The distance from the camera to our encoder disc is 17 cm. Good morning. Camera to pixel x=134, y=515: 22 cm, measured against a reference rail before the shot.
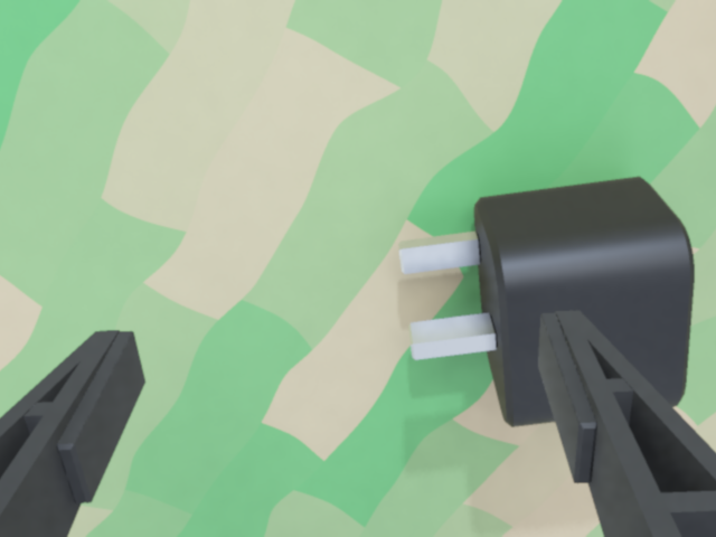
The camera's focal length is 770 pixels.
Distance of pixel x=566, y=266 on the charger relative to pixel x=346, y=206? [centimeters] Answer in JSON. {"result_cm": 5.4}
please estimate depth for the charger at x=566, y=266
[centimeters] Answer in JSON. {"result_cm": 14.1}
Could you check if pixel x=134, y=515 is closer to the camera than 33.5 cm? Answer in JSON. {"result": true}
